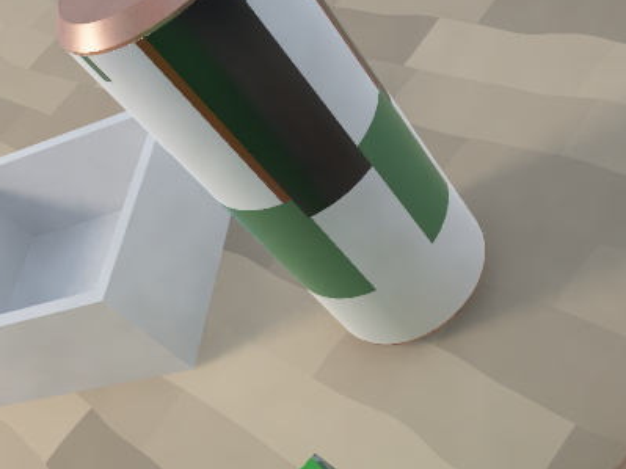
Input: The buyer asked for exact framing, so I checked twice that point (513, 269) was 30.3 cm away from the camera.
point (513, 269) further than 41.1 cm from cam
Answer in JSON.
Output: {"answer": false}
